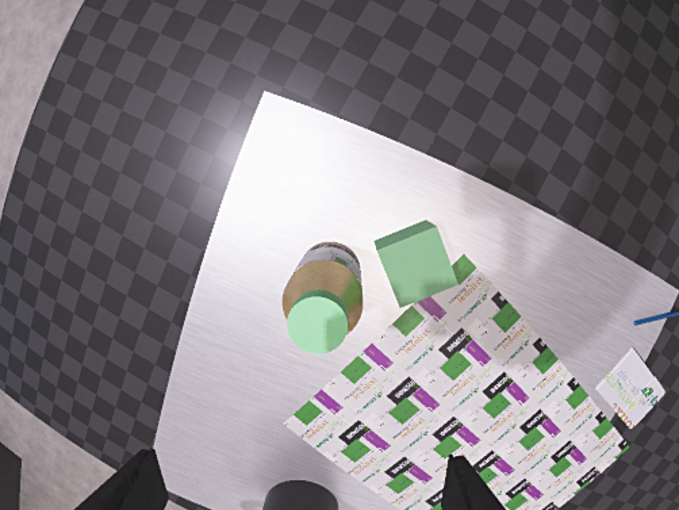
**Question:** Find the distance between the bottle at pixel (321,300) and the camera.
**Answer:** 0.205 meters, roughly.

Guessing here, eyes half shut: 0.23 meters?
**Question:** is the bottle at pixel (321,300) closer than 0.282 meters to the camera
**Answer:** Yes

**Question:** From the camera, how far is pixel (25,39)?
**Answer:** That's 1.041 meters.

